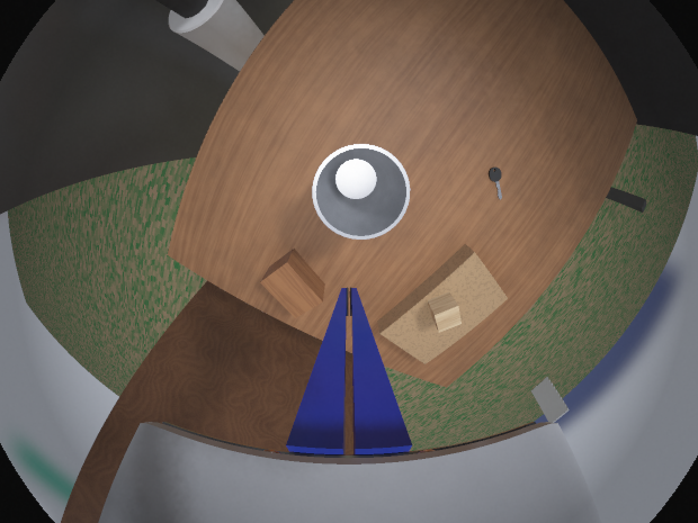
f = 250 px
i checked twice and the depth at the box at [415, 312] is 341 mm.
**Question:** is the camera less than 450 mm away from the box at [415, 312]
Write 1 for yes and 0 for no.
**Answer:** 1

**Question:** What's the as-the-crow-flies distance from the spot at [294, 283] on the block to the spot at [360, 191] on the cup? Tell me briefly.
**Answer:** Straight line: 141 mm.

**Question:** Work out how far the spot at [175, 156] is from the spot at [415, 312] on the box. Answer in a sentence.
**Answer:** It comes to 852 mm.

